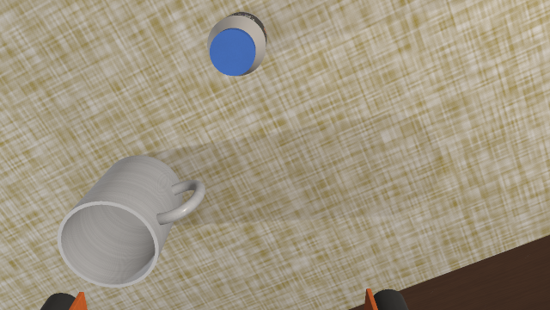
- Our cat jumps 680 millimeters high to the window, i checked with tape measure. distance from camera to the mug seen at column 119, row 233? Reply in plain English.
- About 425 millimeters from the camera.
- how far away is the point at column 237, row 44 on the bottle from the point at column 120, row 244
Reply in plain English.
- About 242 millimeters, straight-line.
